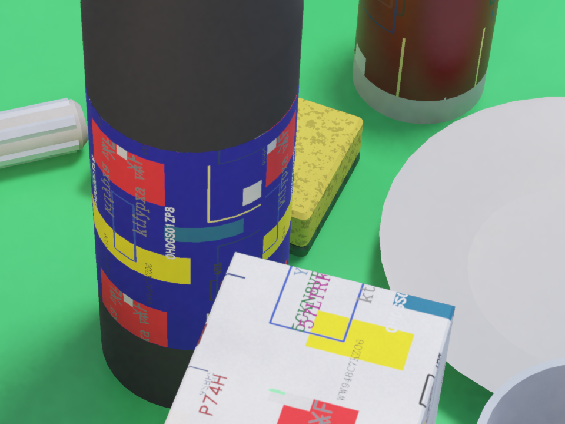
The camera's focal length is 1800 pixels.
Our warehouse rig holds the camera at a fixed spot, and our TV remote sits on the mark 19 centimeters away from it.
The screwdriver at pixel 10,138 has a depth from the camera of 79 centimeters.
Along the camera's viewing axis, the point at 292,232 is 77 centimeters out.
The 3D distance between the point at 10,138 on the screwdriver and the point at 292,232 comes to 13 centimeters.
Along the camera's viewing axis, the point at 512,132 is 81 centimeters out.
